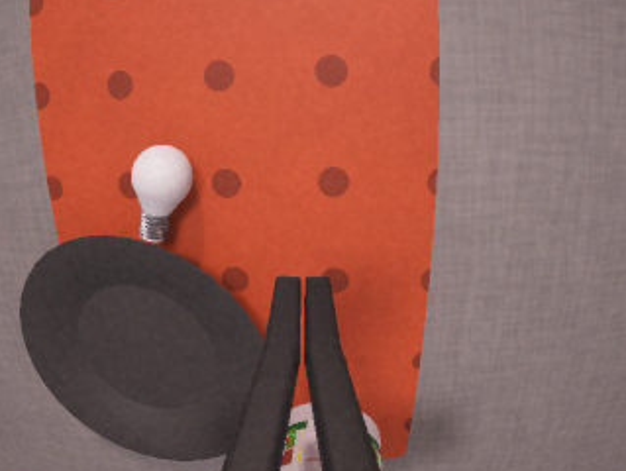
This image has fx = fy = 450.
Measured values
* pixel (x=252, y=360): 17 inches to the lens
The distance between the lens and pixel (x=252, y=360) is 17 inches.
